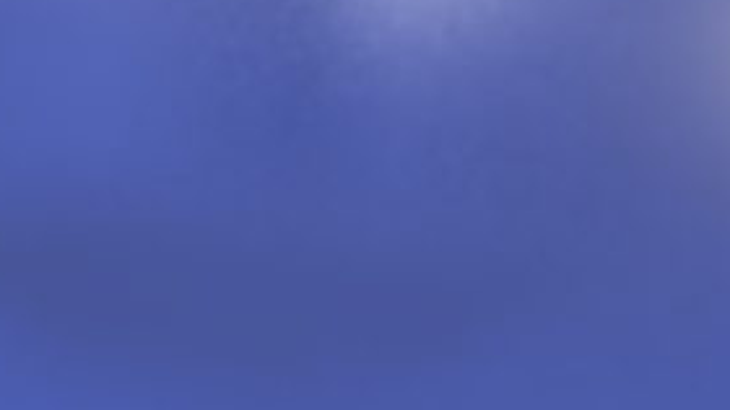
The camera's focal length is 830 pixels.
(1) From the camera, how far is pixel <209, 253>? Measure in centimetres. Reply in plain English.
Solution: In camera coordinates, pixel <209, 253> has a depth of 22.5 centimetres.
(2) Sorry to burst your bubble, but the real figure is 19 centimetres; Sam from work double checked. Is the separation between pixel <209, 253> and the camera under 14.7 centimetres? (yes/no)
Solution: no
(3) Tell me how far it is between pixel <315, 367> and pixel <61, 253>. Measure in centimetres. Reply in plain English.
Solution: The distance from pixel <315, 367> to pixel <61, 253> is 6.9 centimetres.
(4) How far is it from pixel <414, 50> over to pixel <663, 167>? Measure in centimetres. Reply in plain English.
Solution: Pixel <414, 50> and pixel <663, 167> are 6.2 centimetres apart.
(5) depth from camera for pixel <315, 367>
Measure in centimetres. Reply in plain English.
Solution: The depth of pixel <315, 367> is 20.3 centimetres.
